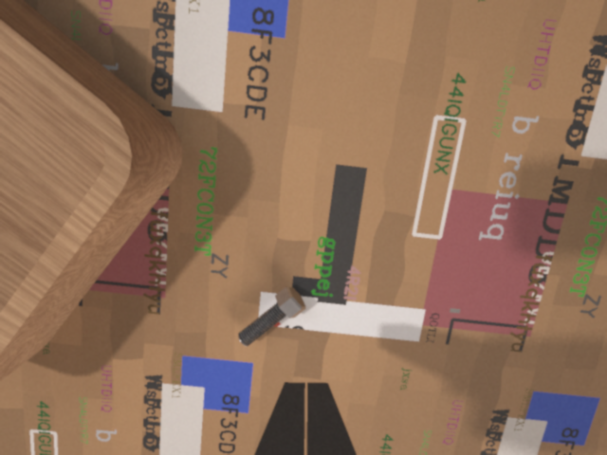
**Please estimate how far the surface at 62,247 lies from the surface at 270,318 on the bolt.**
8.8 centimeters

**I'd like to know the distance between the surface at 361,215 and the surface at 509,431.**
14.4 centimeters

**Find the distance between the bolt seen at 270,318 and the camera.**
16.6 centimeters

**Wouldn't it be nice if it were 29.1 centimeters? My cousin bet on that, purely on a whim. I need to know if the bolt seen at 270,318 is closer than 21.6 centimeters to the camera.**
yes

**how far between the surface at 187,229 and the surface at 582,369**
20.9 centimeters

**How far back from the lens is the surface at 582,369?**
18.3 centimeters

